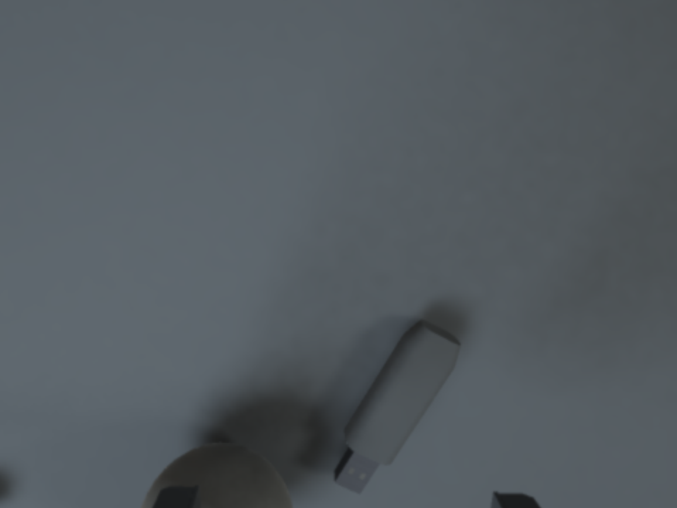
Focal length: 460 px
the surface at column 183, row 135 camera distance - 11.2 cm
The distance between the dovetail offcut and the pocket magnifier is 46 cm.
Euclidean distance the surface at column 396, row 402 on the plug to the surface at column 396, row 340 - 1.6 cm
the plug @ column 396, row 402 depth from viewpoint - 12.4 cm
